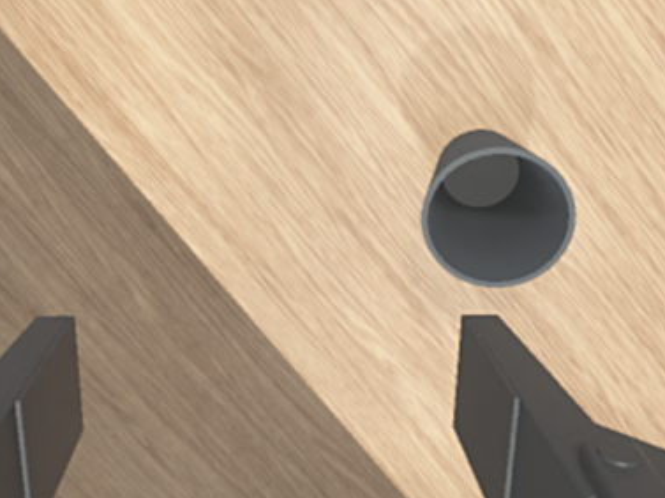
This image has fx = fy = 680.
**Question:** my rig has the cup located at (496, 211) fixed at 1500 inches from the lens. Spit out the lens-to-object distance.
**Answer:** That 1500 inches doesn't fit this picture. I'd estimate 16.3 inches.

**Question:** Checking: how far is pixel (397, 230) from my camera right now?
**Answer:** 17.3 inches

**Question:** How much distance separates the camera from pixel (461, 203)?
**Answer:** 16.6 inches

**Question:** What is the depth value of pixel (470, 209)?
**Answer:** 16.5 inches

